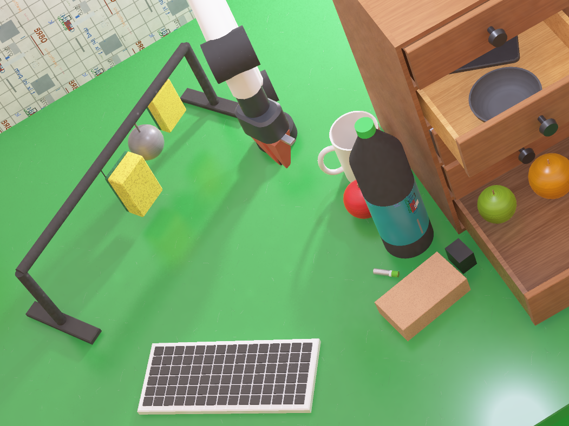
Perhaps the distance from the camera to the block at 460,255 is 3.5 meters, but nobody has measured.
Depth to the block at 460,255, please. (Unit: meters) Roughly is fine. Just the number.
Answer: 2.1
